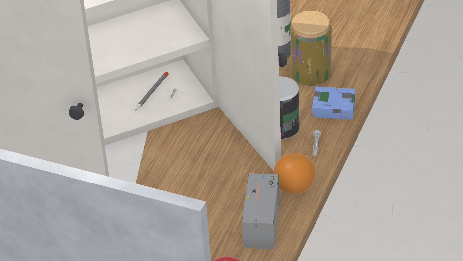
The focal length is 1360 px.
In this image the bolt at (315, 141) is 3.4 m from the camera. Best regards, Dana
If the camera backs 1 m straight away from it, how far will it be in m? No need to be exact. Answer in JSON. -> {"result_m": 4.4}
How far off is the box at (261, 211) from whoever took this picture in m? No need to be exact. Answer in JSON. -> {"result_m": 3.1}
